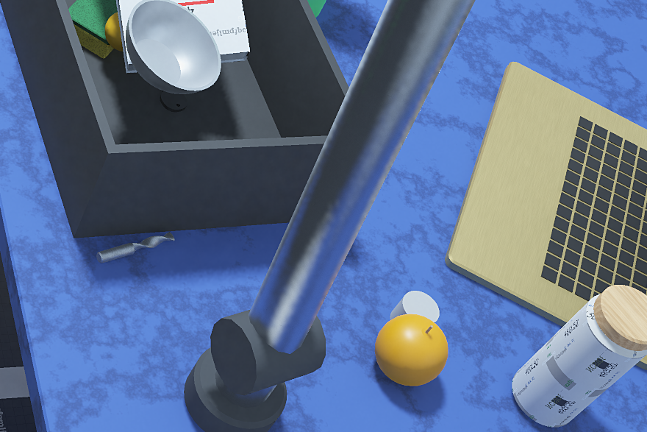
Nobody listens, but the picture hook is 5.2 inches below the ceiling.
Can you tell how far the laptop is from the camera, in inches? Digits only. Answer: 52.5
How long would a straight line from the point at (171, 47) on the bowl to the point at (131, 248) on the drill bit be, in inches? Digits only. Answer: 7.9
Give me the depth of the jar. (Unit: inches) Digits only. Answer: 42.5
